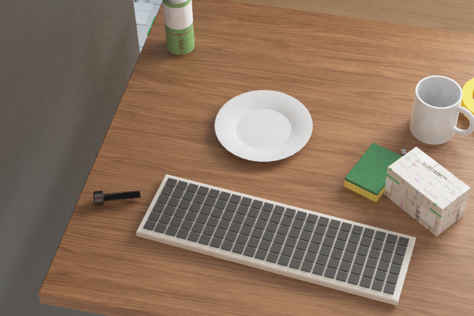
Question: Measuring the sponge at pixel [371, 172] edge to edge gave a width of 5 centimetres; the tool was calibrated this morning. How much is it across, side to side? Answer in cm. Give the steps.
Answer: Actual span ≈ 5.0 cm, as given
There's nothing to calculate: the width is 5.0 cm.
